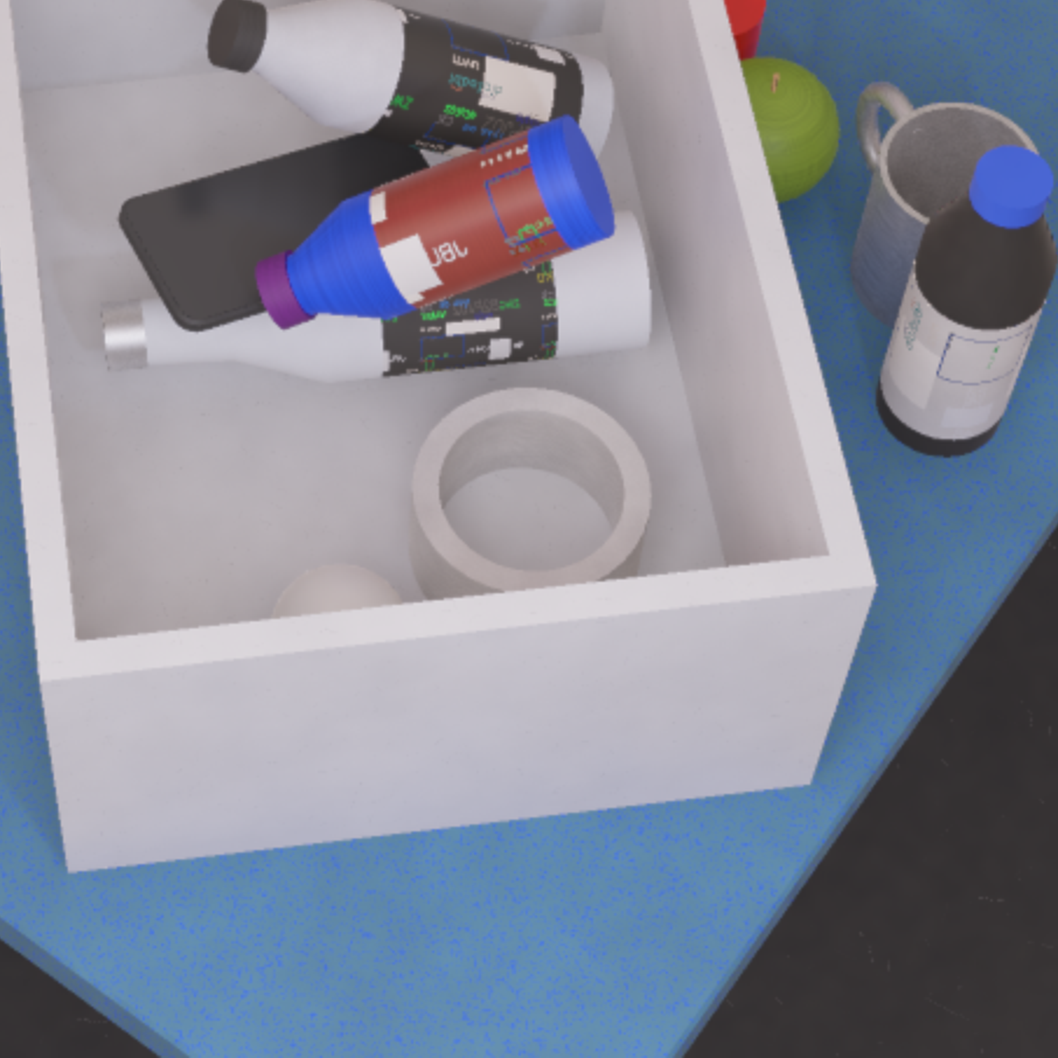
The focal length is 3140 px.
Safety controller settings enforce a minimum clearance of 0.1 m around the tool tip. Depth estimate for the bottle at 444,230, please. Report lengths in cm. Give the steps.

True span ≈ 14.5 cm
Edges: (262, 298), (601, 171)
Apparent span = √((601 - 262)² + (298 - 171)²) = 362 px
Distance = focal length · true span / apparent span = 3140 · 14.5 / 362 = 125.8 cm
